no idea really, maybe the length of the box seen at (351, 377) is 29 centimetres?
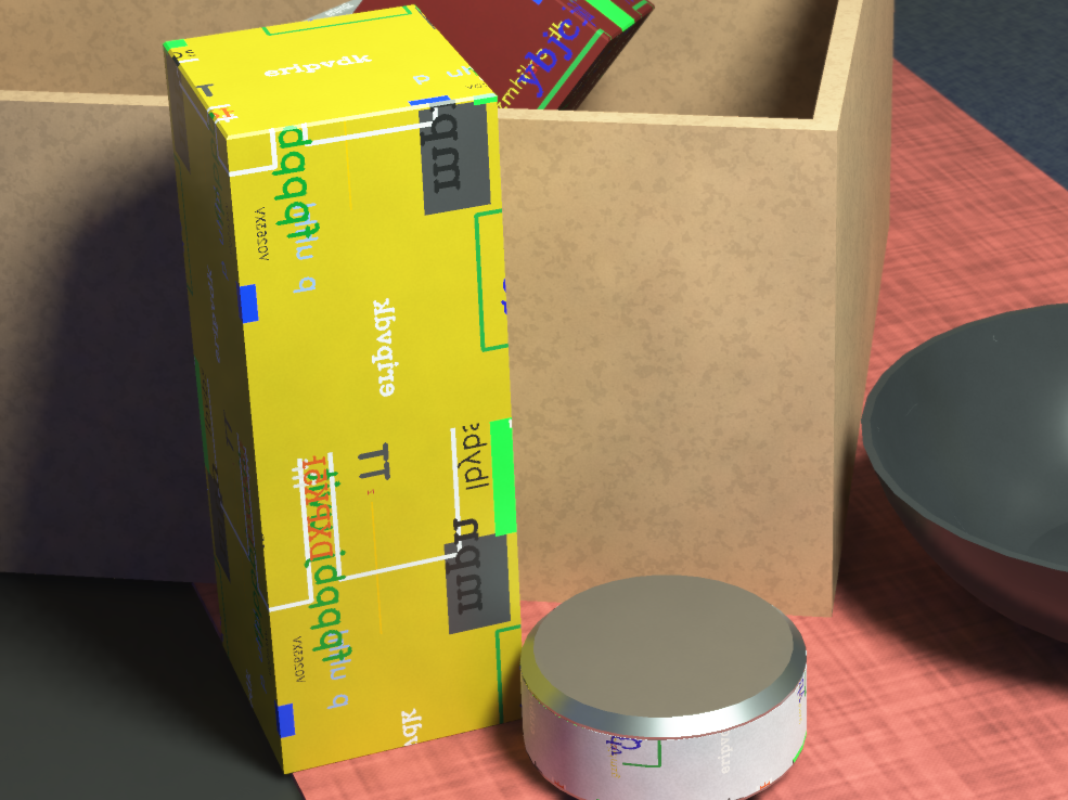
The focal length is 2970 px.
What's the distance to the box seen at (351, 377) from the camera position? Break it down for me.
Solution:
Real span ≈ 21.8 cm
Endpoints: (324, 19), (397, 747)
Span in pixels = √((397 − 324)² + (747 − 19)²) = 732 px
Distance from the camera = focal length × real span ÷ span in pixels = 2970 × 21.8 ÷ 732 = 88.5 cm
